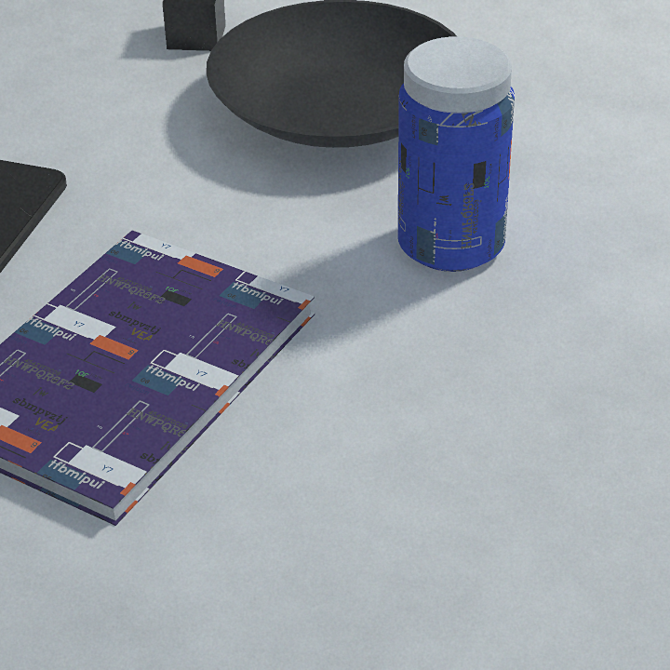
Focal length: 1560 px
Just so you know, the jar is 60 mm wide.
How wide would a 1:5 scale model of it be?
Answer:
12 mm
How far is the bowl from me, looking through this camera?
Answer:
1043 mm
